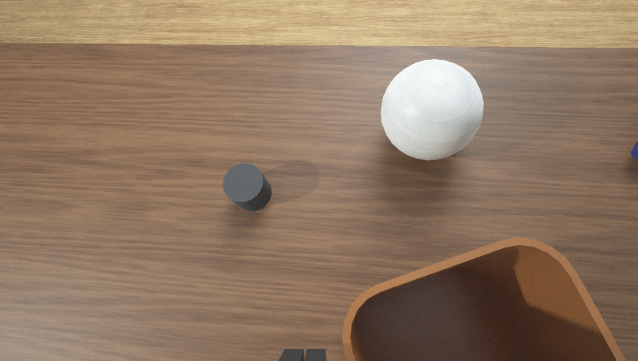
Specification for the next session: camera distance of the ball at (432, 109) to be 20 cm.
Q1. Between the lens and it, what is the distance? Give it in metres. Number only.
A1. 0.181

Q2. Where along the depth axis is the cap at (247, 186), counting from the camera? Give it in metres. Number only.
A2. 0.212

